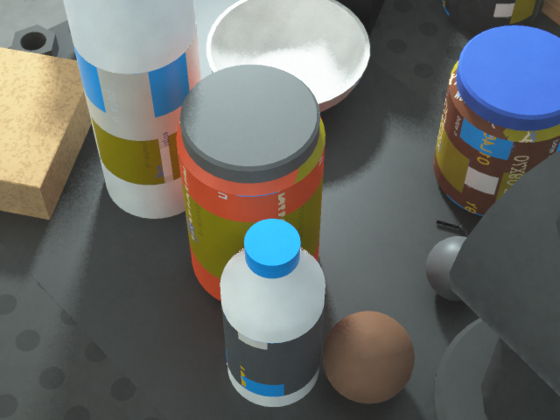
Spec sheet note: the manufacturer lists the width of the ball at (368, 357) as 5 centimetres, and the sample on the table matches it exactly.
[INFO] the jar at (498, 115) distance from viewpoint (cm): 58
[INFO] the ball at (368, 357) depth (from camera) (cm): 55
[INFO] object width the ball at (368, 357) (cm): 5
